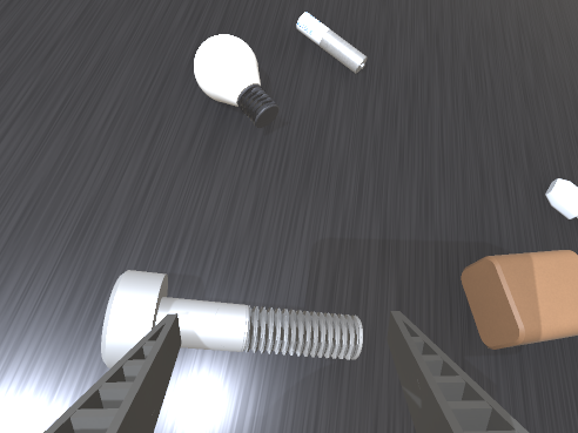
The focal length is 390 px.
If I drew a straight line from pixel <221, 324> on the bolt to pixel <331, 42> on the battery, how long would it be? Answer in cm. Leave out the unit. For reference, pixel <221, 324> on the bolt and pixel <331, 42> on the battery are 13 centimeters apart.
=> 13
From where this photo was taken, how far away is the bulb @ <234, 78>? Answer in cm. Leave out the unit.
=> 13.1
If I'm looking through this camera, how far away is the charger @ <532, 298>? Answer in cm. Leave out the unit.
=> 11.5
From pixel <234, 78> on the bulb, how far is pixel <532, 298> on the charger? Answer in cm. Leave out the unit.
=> 11.8
